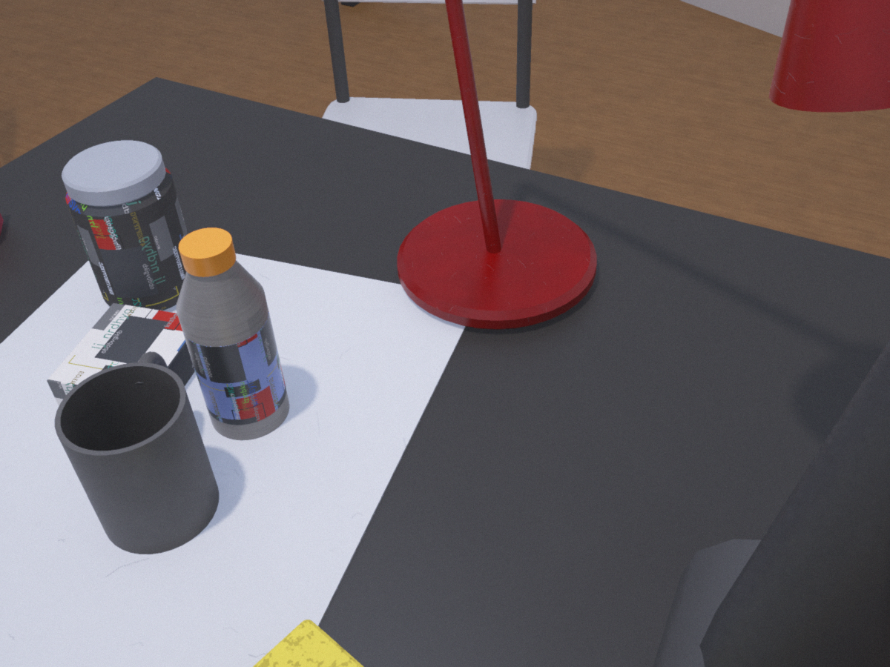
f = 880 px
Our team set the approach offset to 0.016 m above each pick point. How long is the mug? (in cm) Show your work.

Depth ≈ 50.4 cm
Edges: (101, 371), (184, 543)
Apparent size = √((184 - 101)² + (543 - 371)²) = 191 px
Real size = depth · apparent size / focal length = 50.4 · 191 / 880 = 10.9 cm
